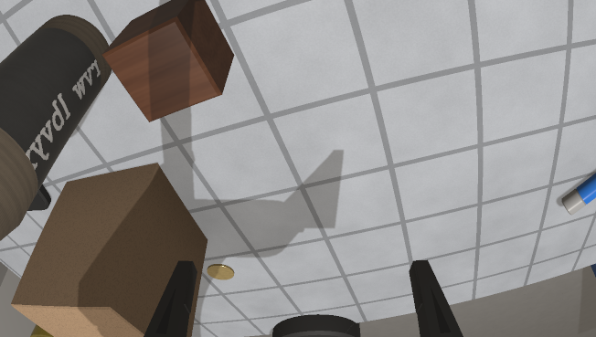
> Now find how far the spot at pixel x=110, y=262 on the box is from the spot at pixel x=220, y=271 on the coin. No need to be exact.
about 5 inches
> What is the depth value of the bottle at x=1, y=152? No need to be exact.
about 4 inches
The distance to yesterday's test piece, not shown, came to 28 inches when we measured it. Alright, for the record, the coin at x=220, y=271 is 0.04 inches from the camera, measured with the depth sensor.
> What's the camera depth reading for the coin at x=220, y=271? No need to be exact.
About 12 inches, going by the photo. Is 0.04 inches a typo?
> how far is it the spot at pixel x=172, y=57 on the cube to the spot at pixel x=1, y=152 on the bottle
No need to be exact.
about 3 inches
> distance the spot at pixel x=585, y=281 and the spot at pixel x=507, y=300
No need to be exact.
about 23 inches
